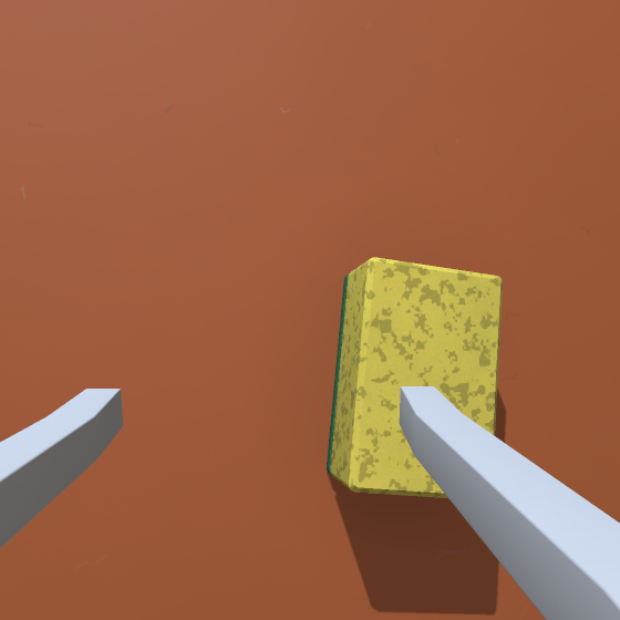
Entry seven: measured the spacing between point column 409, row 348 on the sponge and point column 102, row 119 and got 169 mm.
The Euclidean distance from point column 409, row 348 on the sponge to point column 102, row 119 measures 169 mm.
